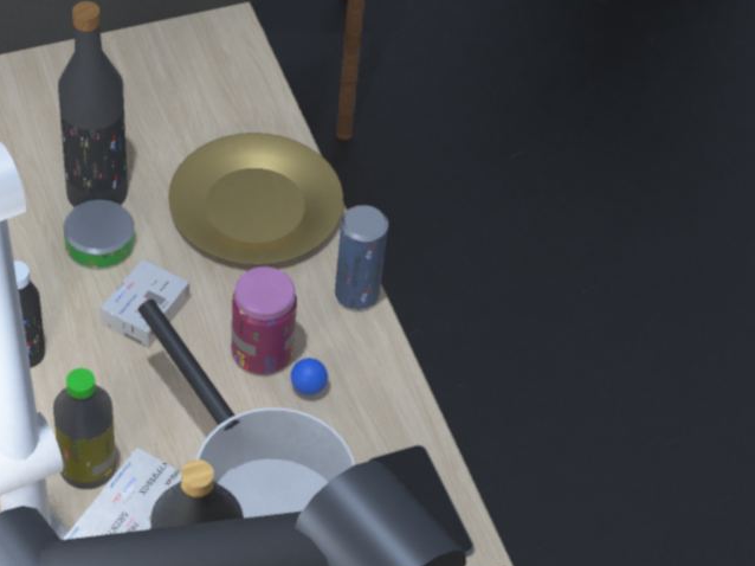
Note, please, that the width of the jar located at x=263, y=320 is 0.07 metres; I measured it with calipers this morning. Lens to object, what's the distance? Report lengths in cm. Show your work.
True span = 7.0 cm (your figure)
Endpoints: (232, 319), (295, 321)
Span in pixels = sqrt((295 - 232)**2 + (321 - 319)**2) = 63 px
Focal length ~ 1900 px
Depth = focal length * true span / span in pixels = 1900 * 7.0 / 63 = 211.1 cm
